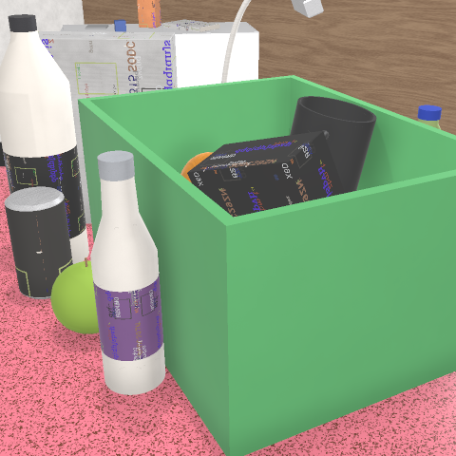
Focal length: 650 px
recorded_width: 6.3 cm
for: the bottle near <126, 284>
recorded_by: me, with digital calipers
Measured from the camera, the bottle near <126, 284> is 63.7 cm away.
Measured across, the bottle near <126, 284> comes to 6.3 cm.
